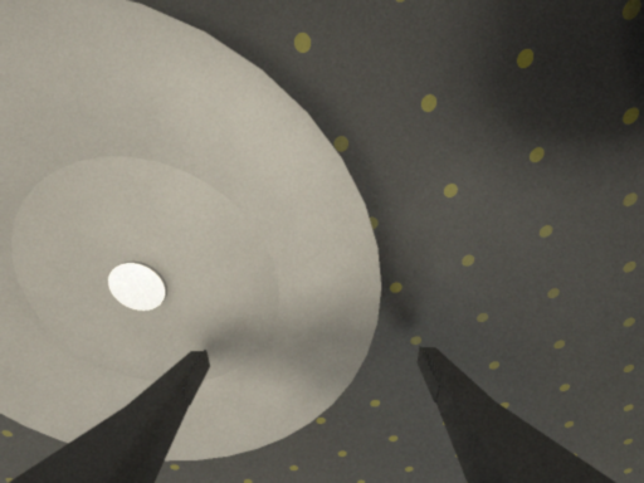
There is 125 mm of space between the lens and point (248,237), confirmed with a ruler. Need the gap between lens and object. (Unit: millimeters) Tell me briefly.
Point (248,237) is at a depth of 125 mm.
